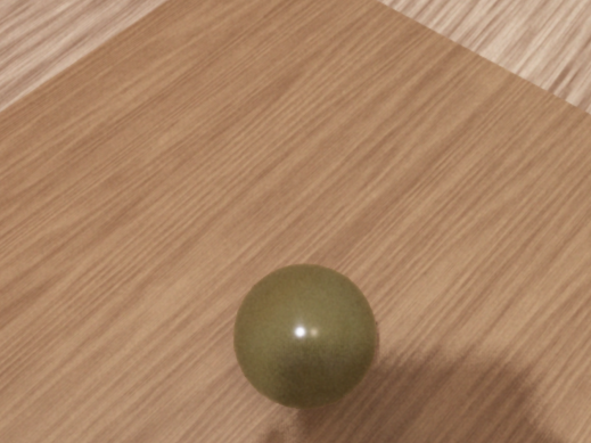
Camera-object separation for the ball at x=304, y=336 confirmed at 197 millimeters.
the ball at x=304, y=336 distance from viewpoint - 197 millimeters
